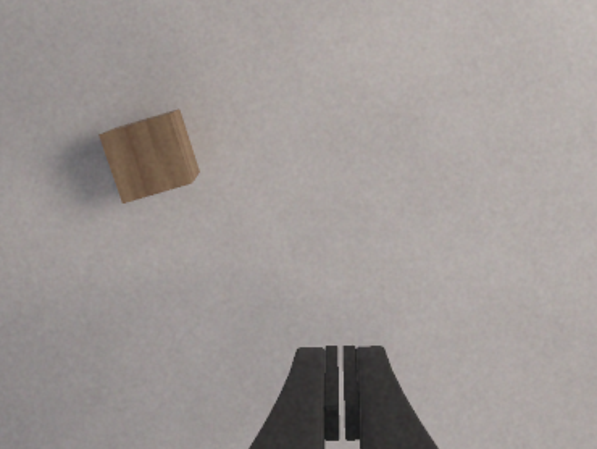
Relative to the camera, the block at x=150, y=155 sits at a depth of 0.2 meters.
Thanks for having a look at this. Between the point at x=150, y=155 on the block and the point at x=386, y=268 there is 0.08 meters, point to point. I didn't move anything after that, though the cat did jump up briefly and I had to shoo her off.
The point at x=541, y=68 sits 0.21 meters from the camera.
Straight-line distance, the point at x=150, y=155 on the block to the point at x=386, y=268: 0.08 meters.
